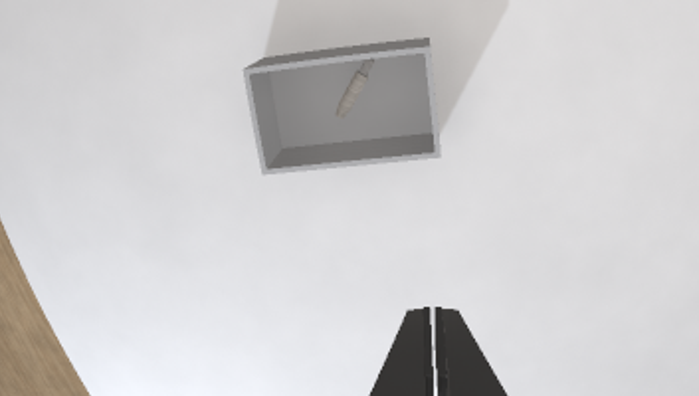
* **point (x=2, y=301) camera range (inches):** 52.3
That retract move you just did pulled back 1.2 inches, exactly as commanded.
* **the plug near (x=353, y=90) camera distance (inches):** 13.2
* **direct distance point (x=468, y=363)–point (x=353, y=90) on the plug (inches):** 9.7
